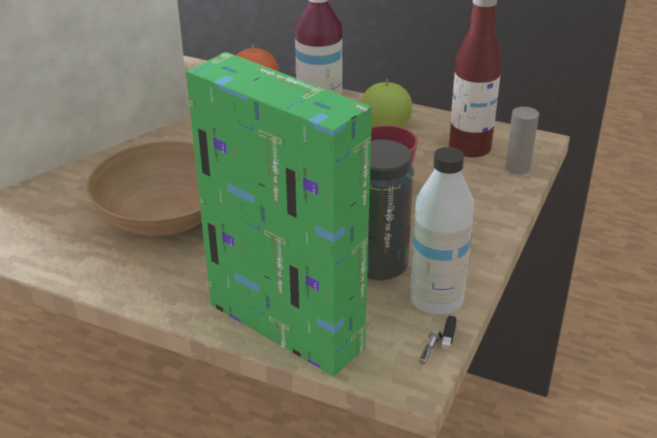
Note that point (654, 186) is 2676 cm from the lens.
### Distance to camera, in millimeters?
2676 cm can't be right. It looks like about 2676mm.

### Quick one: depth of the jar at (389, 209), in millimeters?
975mm

